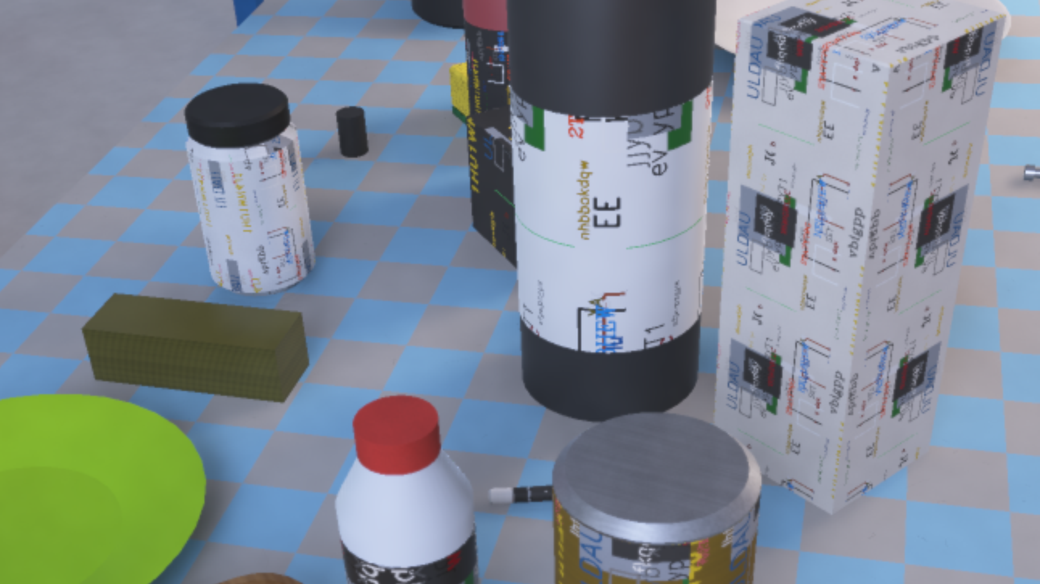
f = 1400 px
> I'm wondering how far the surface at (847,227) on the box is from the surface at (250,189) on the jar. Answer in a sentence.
It's about 13.3 in.
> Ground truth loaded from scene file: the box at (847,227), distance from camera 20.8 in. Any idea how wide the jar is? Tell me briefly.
2.3 in
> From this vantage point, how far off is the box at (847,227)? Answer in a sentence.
That's given as 20.8 in.
